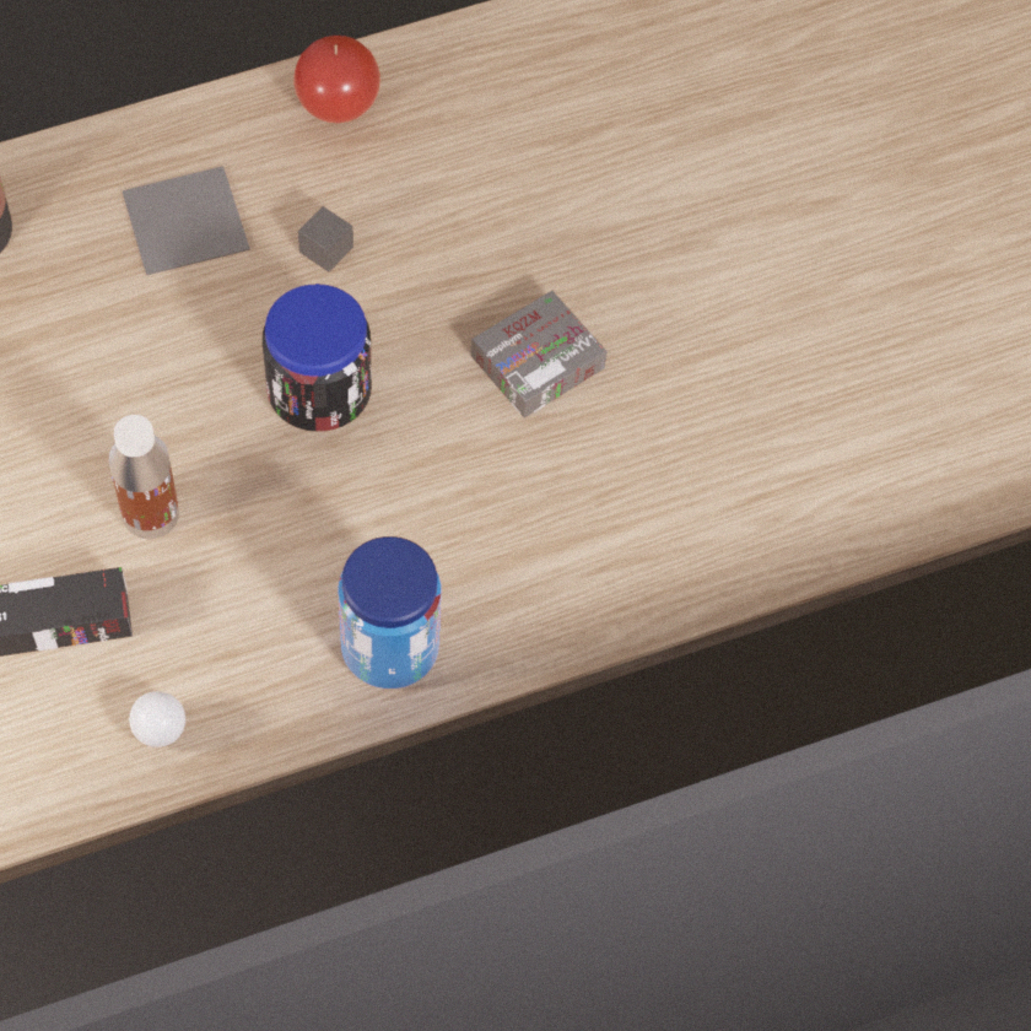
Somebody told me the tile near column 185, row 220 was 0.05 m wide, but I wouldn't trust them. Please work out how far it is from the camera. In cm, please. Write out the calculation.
True span ≈ 9.3 cm
Edge pixels: (134, 233), (236, 207)
Span in the image = √((236 - 134)² + (233 - 207)²) = 105 px
Focal length ≈ 2150 px
Distance from the camera = focal length · true span / span in the image = 2150 · 9.3 / 105 = 190.4 cm
